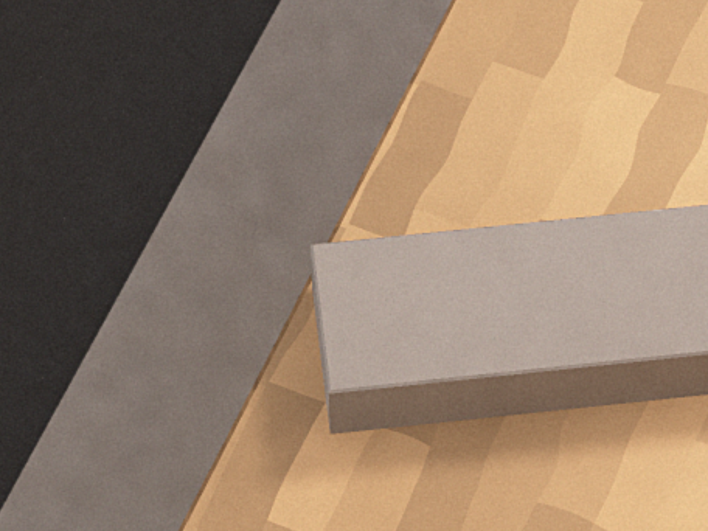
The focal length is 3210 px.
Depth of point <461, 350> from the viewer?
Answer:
1082 millimeters
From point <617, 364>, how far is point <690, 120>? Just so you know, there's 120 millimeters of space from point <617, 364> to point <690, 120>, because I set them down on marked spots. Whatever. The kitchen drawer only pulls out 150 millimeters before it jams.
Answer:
120 millimeters
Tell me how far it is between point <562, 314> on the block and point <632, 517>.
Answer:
69 millimeters
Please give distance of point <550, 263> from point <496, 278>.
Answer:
19 millimeters
